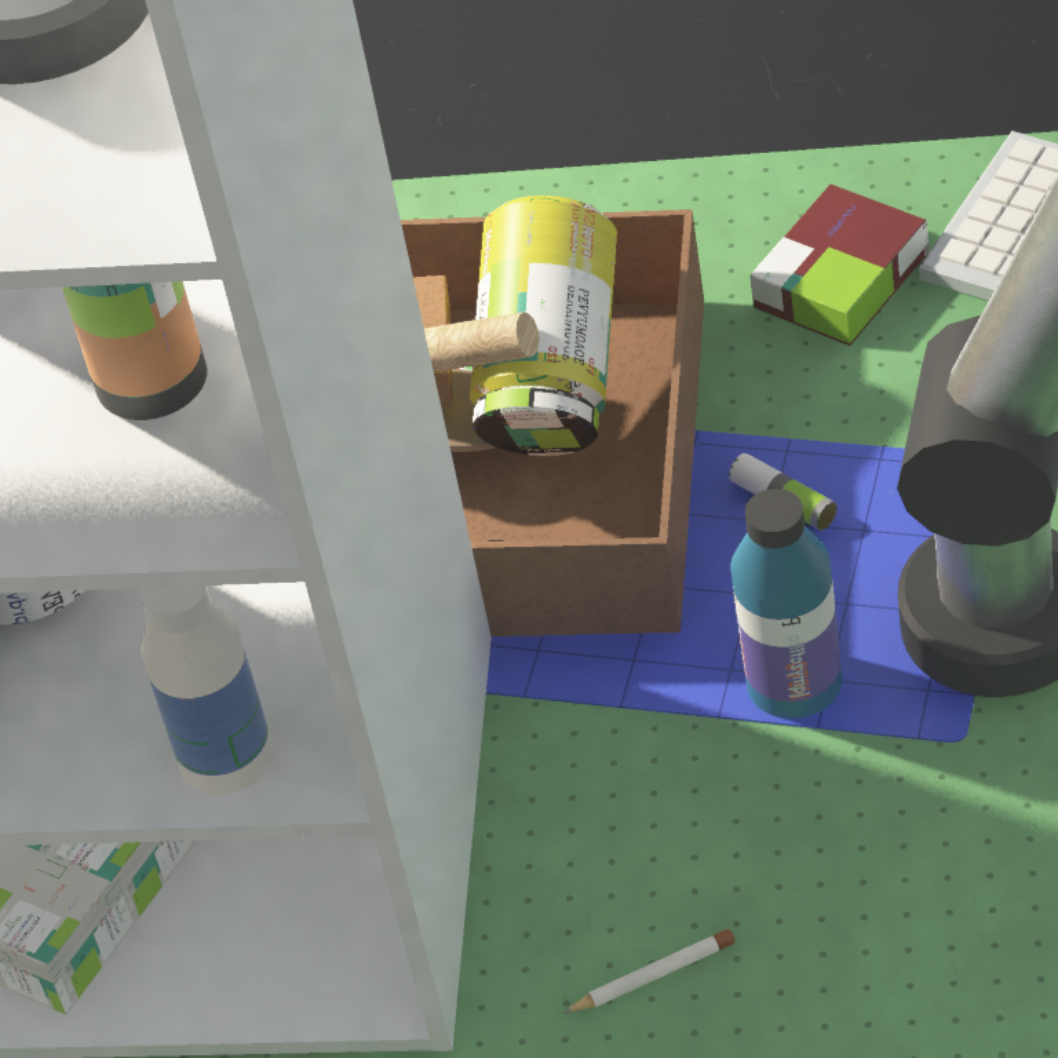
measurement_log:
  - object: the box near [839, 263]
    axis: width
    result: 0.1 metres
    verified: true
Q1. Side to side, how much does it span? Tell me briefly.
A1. 0.1 metres wide.

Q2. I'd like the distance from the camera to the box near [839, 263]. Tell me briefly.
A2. It's 2.21 metres away.

